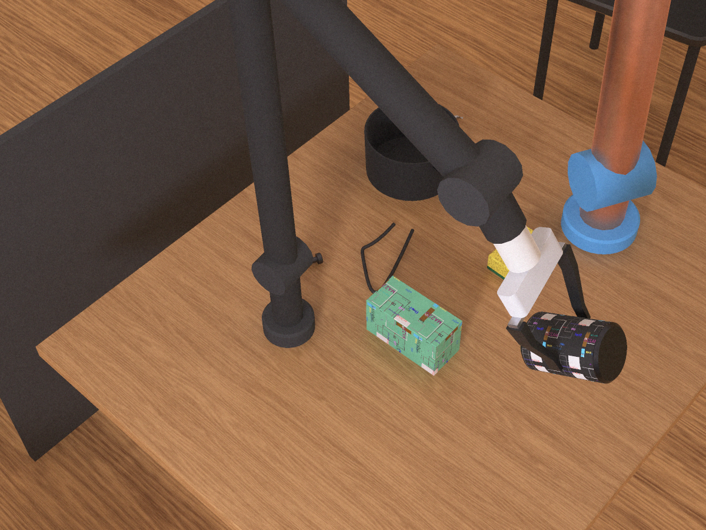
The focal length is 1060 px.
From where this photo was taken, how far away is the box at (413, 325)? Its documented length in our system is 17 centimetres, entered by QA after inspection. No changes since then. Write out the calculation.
True size ≈ 17.0 cm (from the question)
Edge pixels: (371, 295), (455, 353)
Apparent size = √((455 - 371)² + (353 - 295)²) = 102 px
Depth = focal length · true size / apparent size = 1060 · 17.0 / 102 = 176.7 cm
